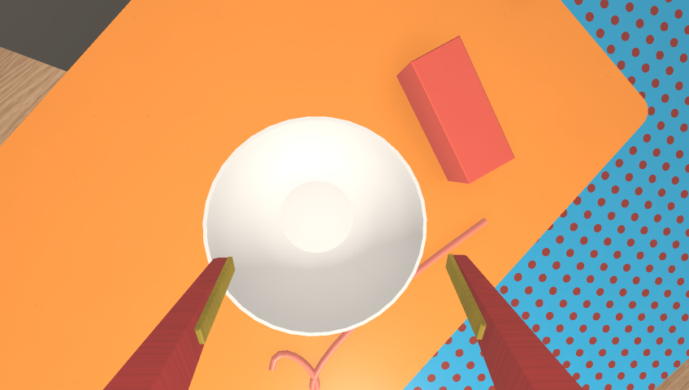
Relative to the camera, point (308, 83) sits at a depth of 12 inches.
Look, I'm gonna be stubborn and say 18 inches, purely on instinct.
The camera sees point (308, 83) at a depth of 12 inches.
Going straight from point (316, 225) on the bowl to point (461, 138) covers 6.1 inches.
